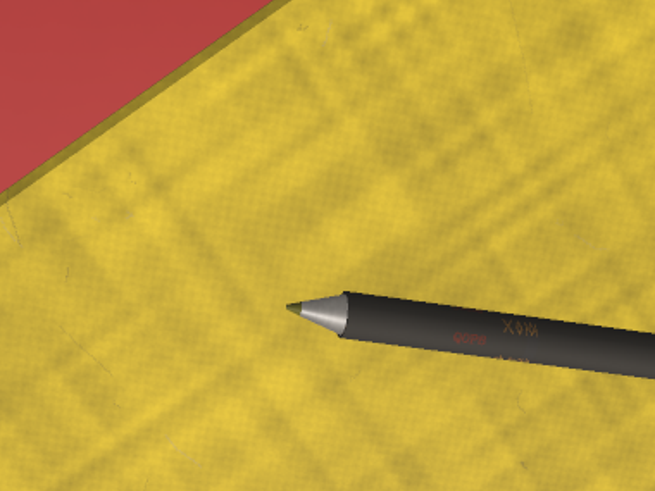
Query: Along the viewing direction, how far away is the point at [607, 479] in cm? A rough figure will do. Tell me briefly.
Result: The point at [607, 479] sits about 18 cm away.
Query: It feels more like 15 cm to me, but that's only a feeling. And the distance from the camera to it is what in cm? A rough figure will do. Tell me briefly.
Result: Maybe 18 cm.
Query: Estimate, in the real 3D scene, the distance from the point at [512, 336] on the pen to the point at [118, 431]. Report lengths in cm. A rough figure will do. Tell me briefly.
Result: Straight line: 8 cm.
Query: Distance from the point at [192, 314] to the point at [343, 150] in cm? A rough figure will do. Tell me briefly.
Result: roughly 5 cm
